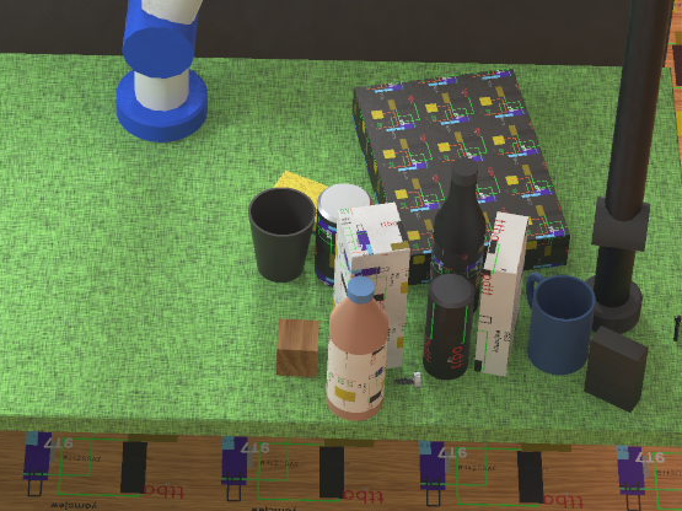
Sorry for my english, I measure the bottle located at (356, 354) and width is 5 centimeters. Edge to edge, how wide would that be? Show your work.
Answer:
Real size = 5.0 cm (from the question)
There's nothing to calculate: the width is 5.0 cm.
